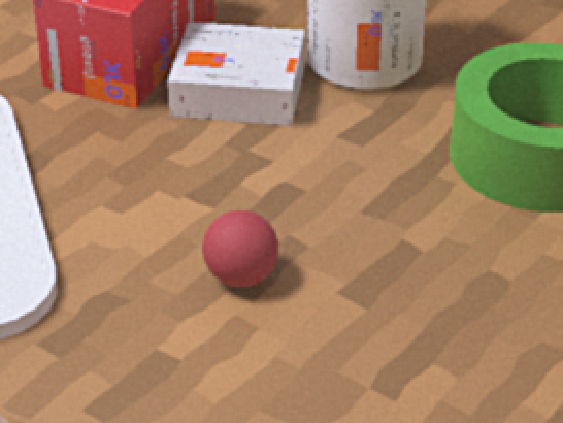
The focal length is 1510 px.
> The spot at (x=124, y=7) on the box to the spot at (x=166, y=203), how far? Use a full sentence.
In the real scene, the spot at (x=124, y=7) on the box and the spot at (x=166, y=203) are separated by 132mm, point to point.
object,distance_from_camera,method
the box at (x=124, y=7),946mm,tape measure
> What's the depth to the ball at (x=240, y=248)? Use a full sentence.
The range from the camera to the ball at (x=240, y=248) is 818mm.
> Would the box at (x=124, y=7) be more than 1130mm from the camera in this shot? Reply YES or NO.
NO
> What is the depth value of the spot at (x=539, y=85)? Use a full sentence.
Relative to the camera, the spot at (x=539, y=85) sits at a depth of 958mm.
